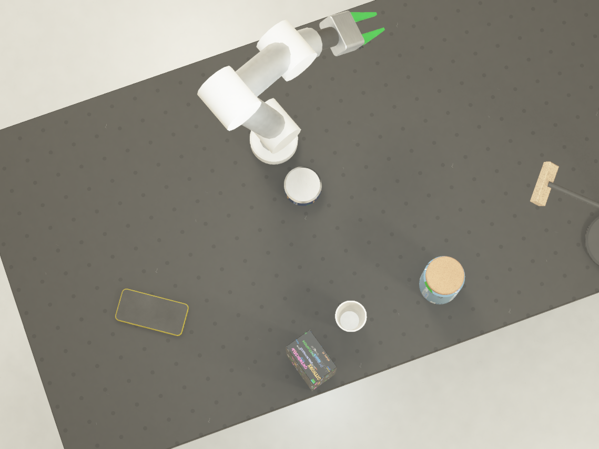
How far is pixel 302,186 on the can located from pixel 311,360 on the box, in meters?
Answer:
~0.42m
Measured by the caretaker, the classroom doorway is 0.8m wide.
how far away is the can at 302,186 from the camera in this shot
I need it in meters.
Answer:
~3.37m
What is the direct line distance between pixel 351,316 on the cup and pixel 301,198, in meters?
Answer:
~0.28m
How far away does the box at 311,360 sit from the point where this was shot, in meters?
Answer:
~3.16m
